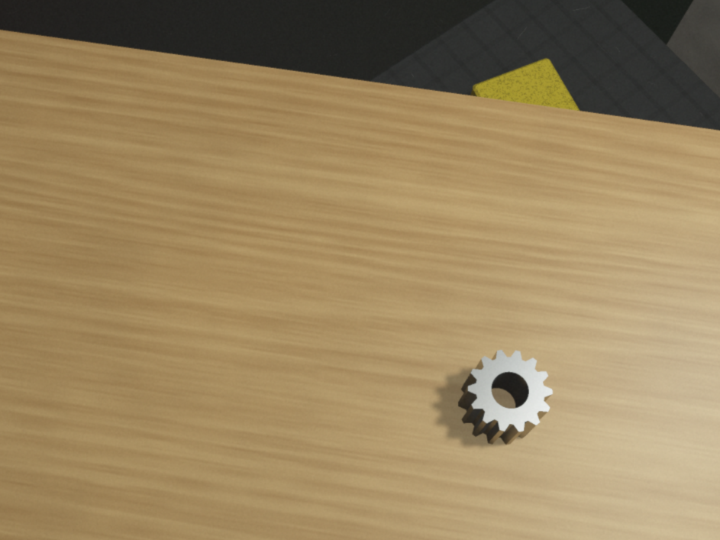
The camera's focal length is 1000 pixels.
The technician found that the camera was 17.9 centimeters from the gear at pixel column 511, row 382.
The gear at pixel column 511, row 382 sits 17.9 centimeters from the camera.
